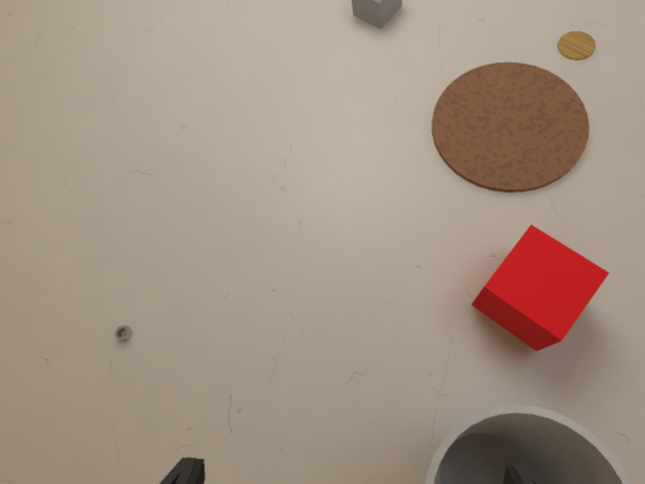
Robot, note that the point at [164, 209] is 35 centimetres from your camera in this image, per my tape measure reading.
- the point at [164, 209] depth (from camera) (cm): 35
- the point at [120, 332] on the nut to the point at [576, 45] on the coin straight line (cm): 39
